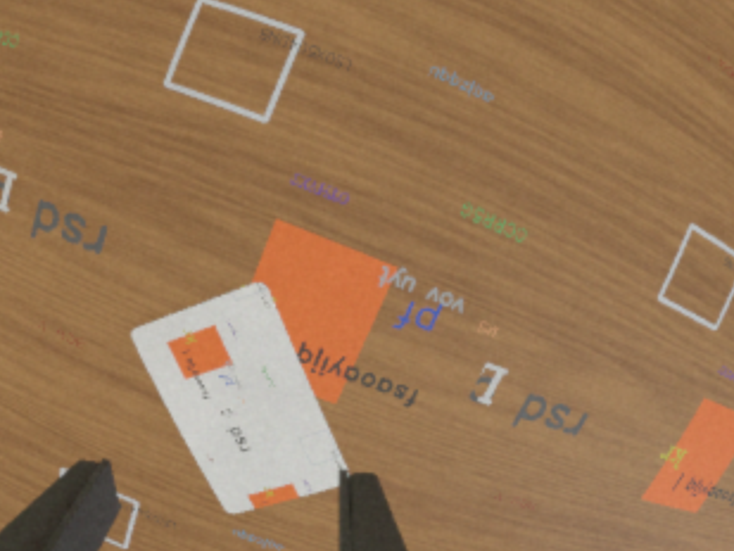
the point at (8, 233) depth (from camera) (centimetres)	16.6
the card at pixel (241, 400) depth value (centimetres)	18.5
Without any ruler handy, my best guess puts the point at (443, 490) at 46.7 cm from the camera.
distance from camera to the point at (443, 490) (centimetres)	20
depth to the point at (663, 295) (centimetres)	18.5
